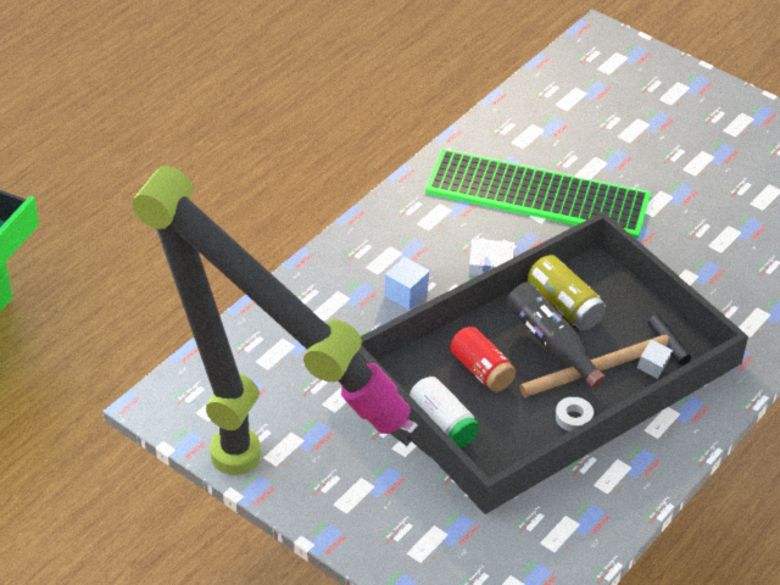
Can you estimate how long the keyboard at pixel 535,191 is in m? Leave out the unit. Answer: 0.43
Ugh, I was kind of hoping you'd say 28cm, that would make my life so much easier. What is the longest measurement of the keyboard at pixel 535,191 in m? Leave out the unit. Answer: 0.43
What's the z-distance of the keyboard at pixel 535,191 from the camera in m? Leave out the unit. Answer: 3.56
